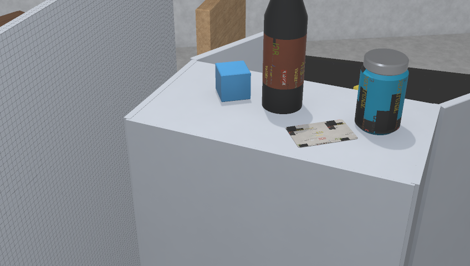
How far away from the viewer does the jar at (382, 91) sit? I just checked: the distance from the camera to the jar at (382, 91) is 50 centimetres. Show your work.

Depth ~ 50.0 cm (given)
No estimate is needed, so the answer is 50.0 cm.
